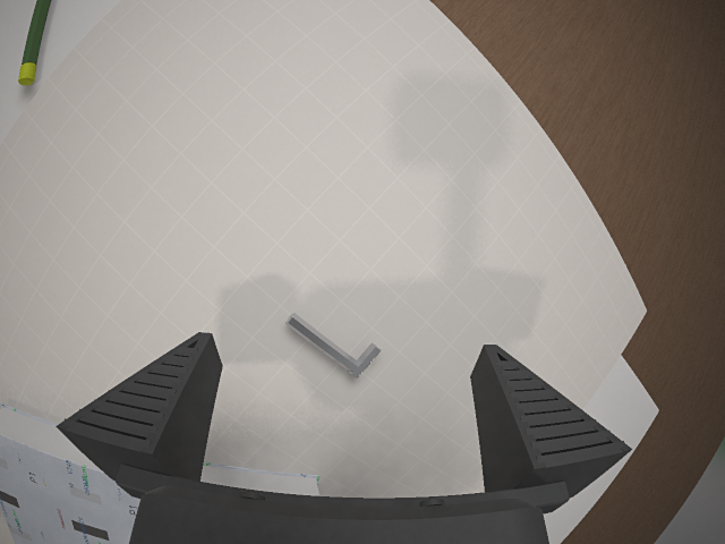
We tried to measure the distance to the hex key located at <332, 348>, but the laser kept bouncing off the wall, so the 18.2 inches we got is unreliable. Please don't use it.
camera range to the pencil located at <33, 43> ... 3.9 inches.
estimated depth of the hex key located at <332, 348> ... 6.1 inches.
